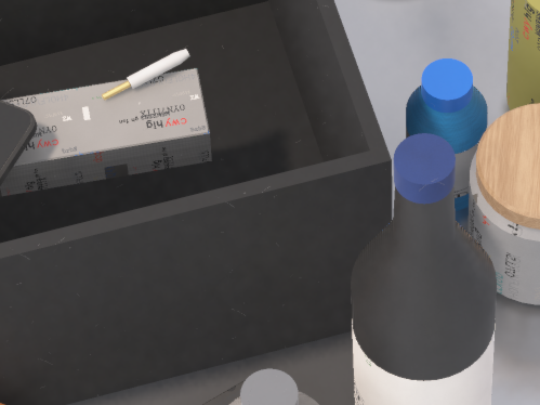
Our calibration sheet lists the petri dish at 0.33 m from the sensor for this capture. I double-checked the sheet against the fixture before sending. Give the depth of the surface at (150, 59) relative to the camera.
about 1.72 m
